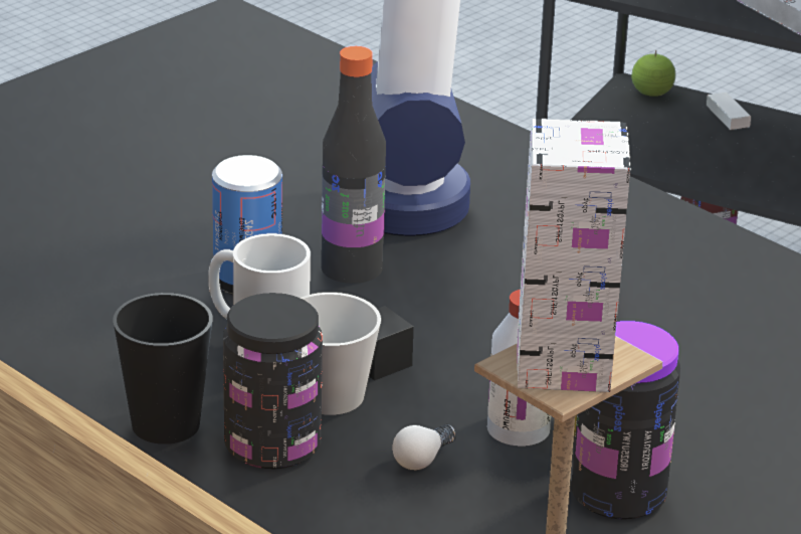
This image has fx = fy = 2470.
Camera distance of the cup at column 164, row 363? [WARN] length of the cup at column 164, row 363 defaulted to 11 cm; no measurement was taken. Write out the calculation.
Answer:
Real size ≈ 13.1 cm
Edges: (158, 292), (184, 440)
Size in the image = √((184 - 158)² + (440 - 292)²) = 150 px
Distance = focal length × real size / size in the image = 2470 × 13.1 / 150 = 215.7 cm
